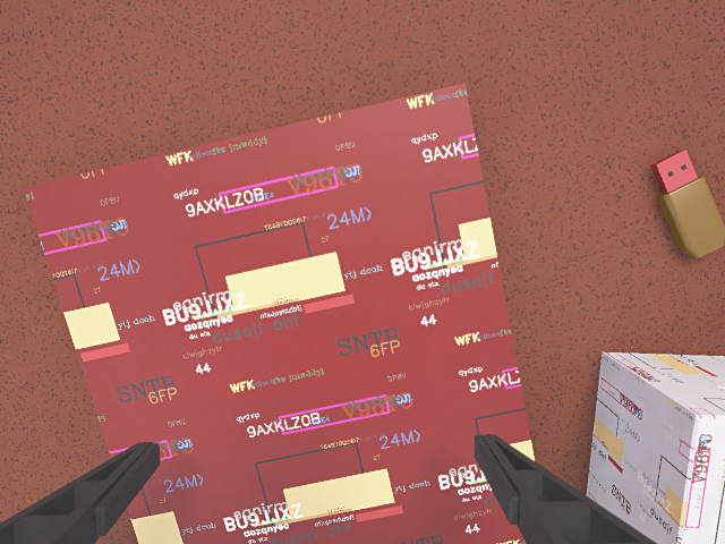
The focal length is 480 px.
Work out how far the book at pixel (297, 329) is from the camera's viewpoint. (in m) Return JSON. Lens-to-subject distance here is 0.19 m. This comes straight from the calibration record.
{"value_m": 0.19}
